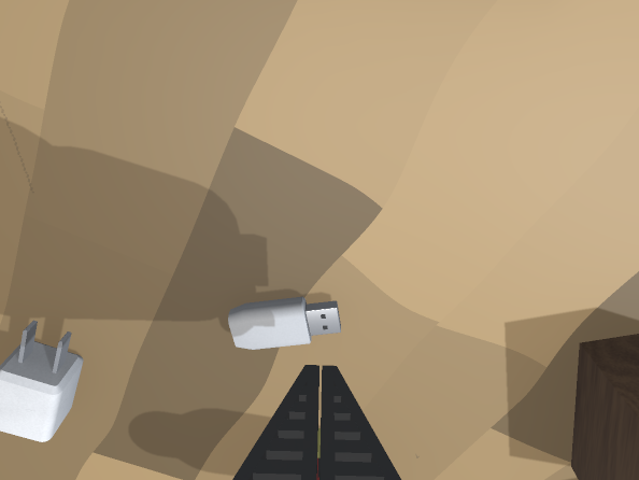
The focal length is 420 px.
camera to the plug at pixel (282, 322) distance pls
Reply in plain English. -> The camera is separated from the plug at pixel (282, 322) by 15.5 cm.
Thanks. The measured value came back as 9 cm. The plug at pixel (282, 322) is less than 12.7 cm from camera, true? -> yes
